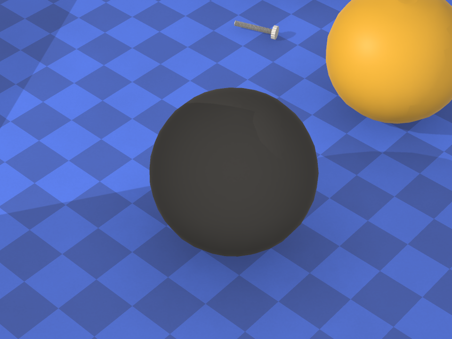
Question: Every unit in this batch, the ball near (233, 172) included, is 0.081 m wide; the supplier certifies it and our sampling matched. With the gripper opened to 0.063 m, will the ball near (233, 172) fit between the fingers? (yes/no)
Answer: no

